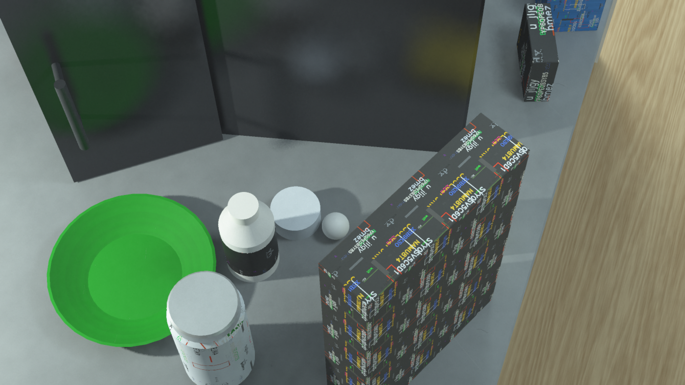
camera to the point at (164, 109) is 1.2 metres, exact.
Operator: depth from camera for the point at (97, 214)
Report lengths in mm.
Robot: It's 1223 millimeters away.
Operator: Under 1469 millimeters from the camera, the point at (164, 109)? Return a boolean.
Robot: true
